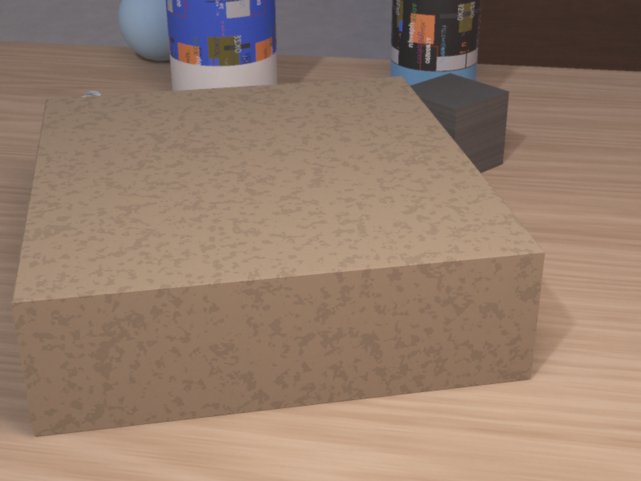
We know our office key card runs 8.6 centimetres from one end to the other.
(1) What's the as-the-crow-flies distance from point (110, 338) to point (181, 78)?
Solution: about 35.3 centimetres
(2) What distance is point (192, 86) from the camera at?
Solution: about 69.4 centimetres
